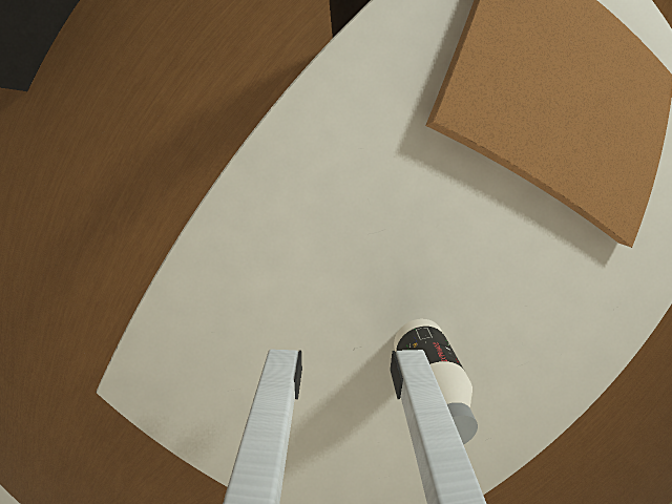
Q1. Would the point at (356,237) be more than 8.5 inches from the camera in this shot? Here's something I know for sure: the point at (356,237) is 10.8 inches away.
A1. yes

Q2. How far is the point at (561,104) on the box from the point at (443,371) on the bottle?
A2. about 9.3 inches

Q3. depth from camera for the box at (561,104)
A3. about 8.6 inches

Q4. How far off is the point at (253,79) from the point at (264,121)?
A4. about 26.4 inches

